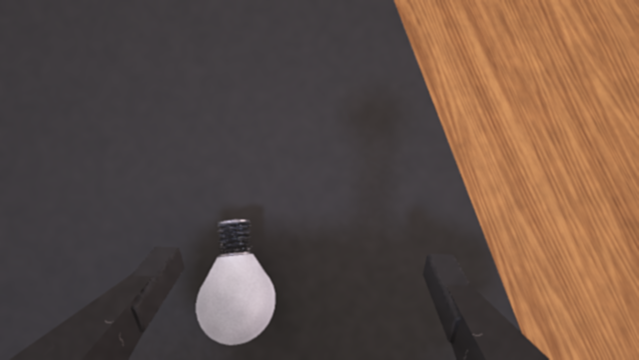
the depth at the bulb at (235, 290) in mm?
129 millimetres
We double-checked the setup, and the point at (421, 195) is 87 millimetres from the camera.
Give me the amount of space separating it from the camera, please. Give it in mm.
87 millimetres
